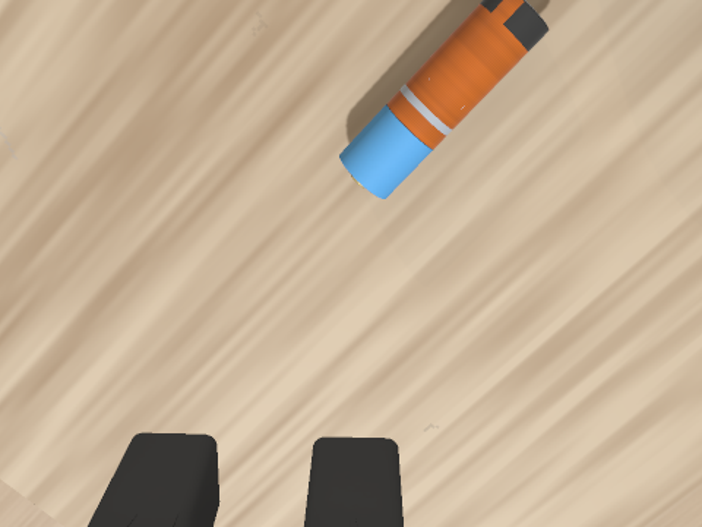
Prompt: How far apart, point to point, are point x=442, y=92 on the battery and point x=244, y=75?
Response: 4.6 centimeters

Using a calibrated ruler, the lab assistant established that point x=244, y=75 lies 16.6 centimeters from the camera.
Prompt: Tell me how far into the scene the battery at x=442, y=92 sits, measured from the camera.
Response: 15.1 centimeters

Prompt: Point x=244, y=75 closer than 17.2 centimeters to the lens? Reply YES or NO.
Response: YES

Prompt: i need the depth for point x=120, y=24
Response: 16.4 centimeters

